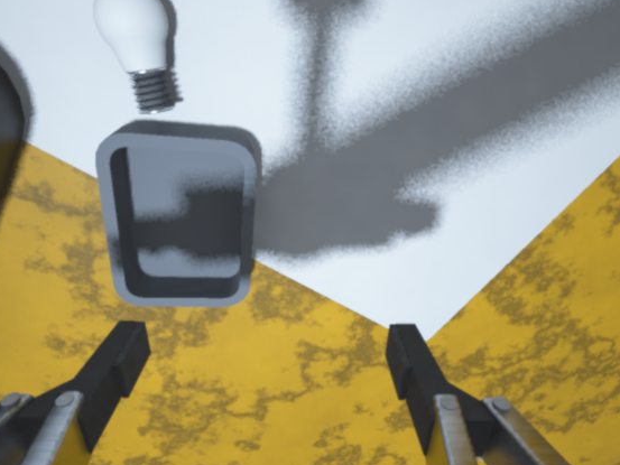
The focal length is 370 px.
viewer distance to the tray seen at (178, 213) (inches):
7.8
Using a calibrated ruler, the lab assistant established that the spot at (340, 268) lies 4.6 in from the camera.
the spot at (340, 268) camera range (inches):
4.6
